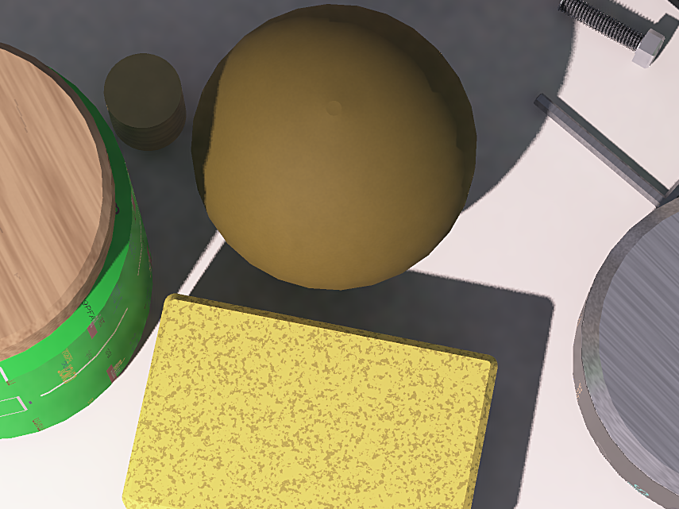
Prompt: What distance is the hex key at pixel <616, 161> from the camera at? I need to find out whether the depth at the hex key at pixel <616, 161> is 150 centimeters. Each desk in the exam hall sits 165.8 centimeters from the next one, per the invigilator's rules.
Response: 73.2 centimeters.

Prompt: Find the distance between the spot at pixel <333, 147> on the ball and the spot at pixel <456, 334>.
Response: 8.6 centimeters.

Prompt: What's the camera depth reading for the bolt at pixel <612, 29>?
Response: 73.7 centimeters.

